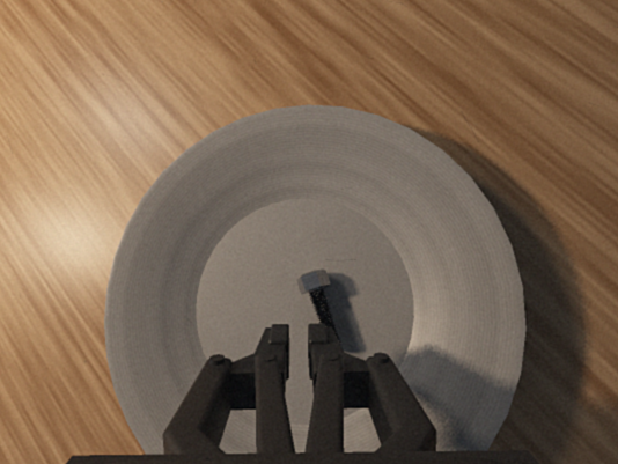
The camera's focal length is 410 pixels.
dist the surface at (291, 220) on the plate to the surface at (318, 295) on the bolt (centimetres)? 4.1
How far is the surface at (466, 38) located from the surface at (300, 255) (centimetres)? 13.2
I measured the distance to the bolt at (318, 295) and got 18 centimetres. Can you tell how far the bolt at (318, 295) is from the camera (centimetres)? 18
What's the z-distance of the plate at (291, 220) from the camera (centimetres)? 19.8
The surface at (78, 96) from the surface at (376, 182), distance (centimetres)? 18.8
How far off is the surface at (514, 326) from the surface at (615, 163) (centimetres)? 8.5
